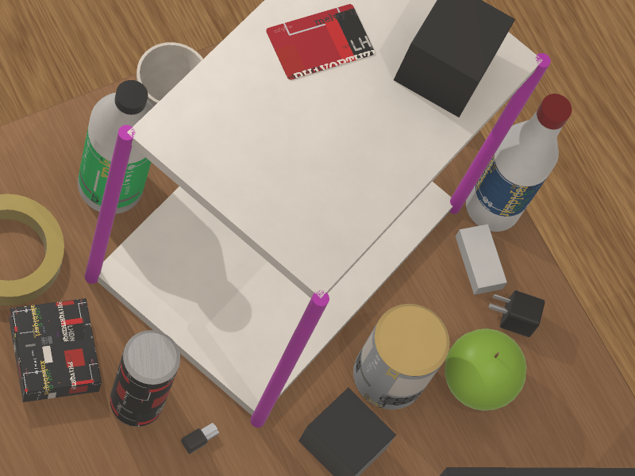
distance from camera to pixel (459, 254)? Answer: 7.2 feet
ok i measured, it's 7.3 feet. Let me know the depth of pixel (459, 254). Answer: 7.3 feet
